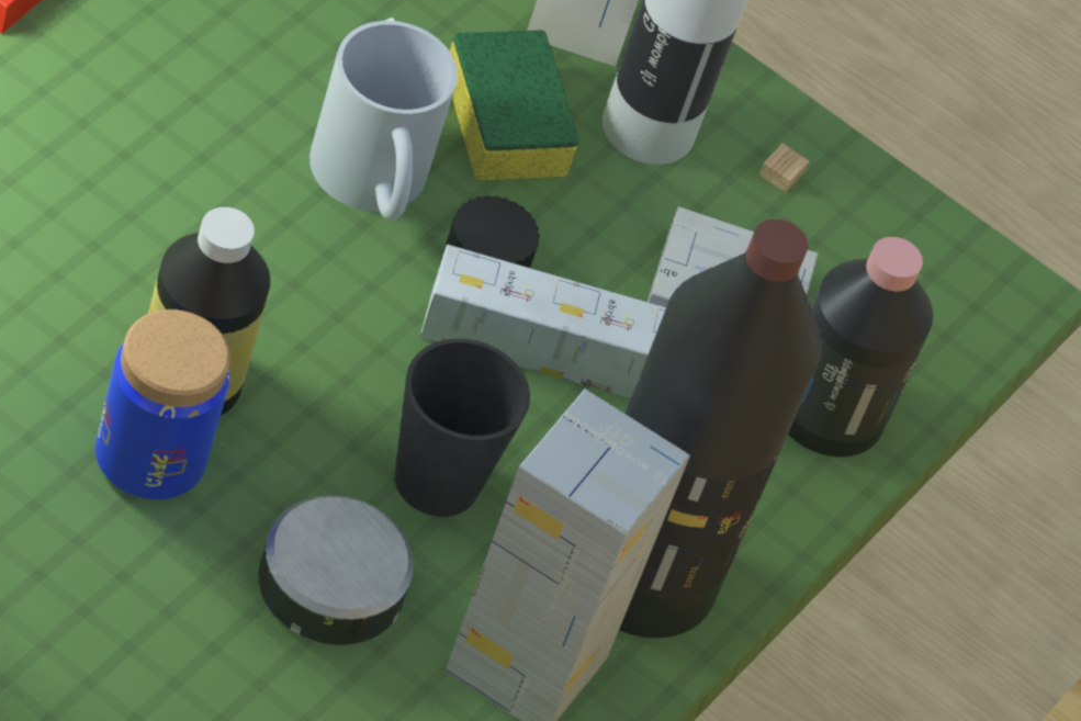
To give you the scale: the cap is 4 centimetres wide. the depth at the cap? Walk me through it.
Real size ≈ 4.0 cm (your figure)
Edges: (454, 219), (538, 237)
Apparent size = √((538 − 454)² + (237 − 219)²) = 86 px
Focal length ≈ 4550 px
Depth = focal length × real size / apparent size = 4550 × 4.0 / 86 = 211.6 cm
